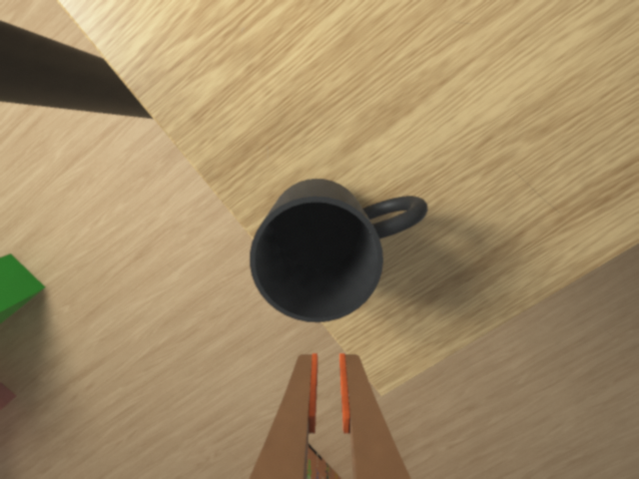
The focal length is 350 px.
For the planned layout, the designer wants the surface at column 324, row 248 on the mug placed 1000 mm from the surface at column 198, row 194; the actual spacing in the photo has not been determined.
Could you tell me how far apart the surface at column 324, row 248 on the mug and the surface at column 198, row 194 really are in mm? 912 mm
